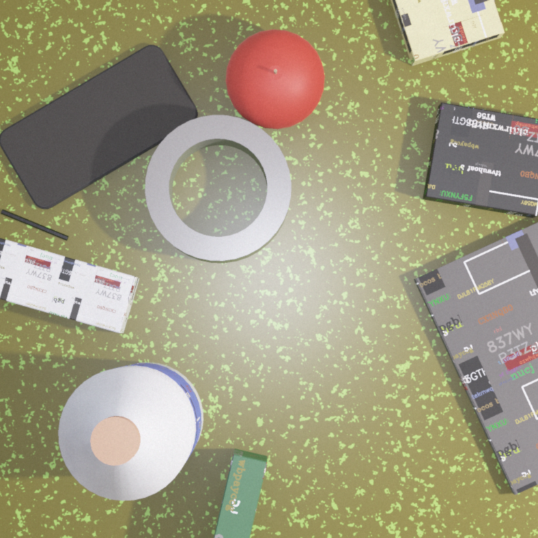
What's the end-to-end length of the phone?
15 cm
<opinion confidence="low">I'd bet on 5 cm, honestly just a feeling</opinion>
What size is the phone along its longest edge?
15 cm
